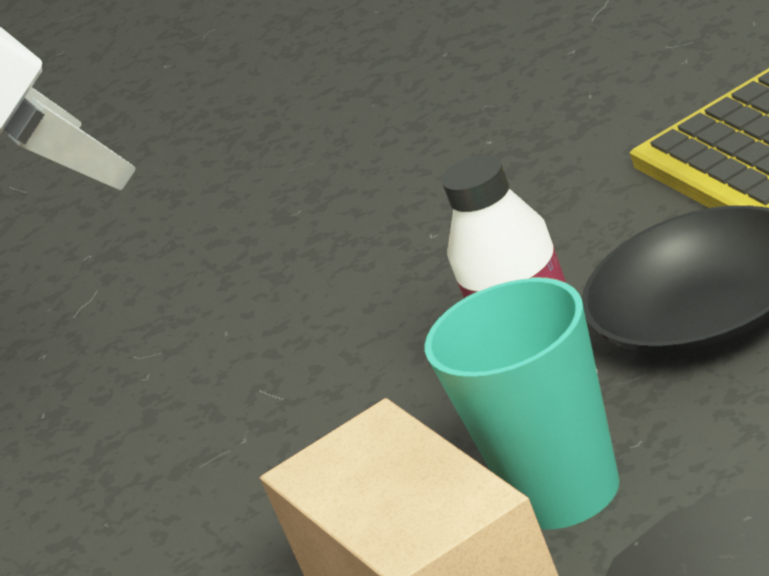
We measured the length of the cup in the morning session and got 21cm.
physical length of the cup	21cm
